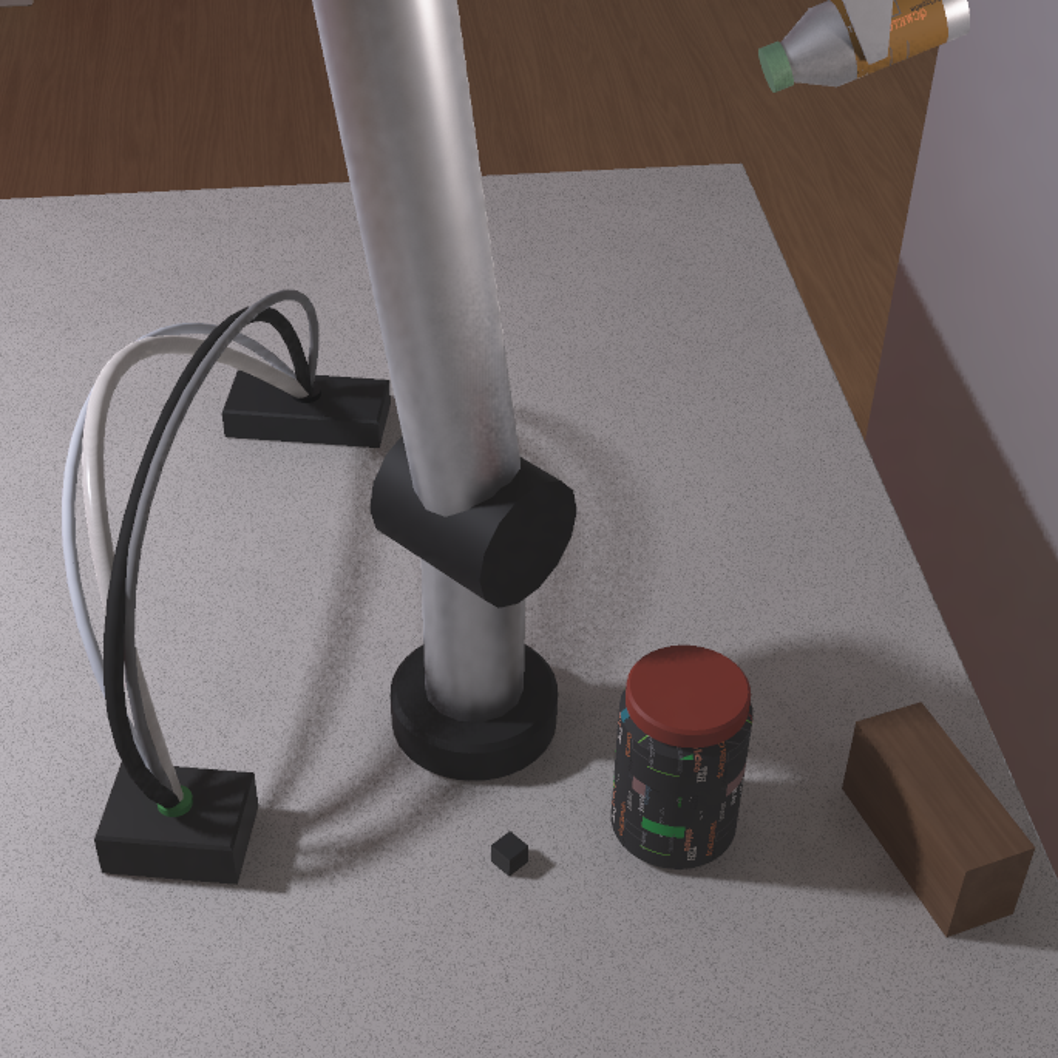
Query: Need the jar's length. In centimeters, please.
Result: Around 14.2 cm, longest side.
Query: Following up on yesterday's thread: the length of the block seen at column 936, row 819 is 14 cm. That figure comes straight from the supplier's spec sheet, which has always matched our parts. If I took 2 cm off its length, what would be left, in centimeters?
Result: It works out to 12 cm.
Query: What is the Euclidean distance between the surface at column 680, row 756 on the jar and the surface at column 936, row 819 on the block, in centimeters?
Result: Straight line: 15.9 cm.
